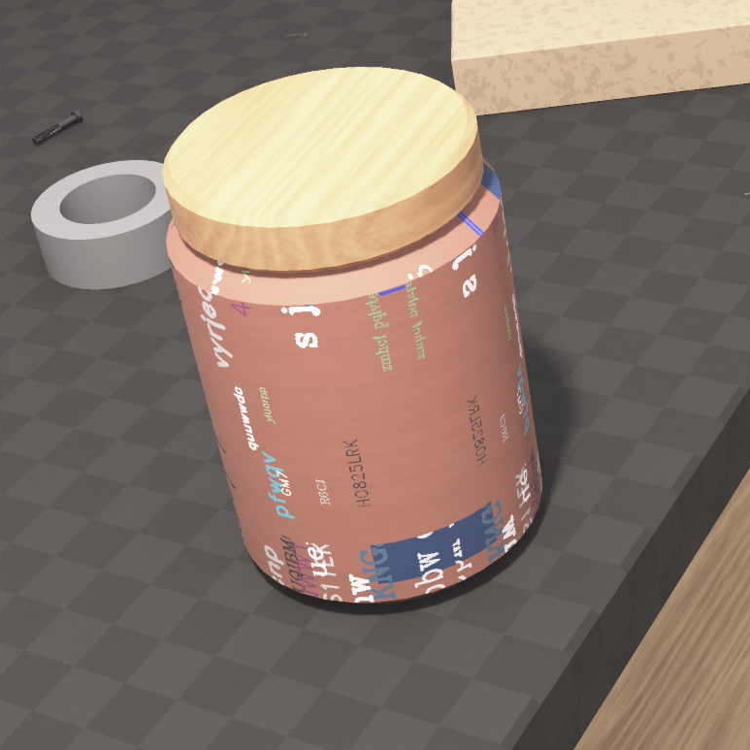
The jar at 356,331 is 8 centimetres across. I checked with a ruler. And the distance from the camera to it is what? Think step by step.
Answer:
True span ≈ 8.0 cm (as stated)
Edge pixels: (196, 359), (517, 313)
Span in the image = sqrt((517 - 196)^2 + (359 - 313)^2) = 324 px
Focal length ≈ 1880 px
Depth = focal length * true span / span in the image = 1880 * 8.0 / 324 = 46.4 cm
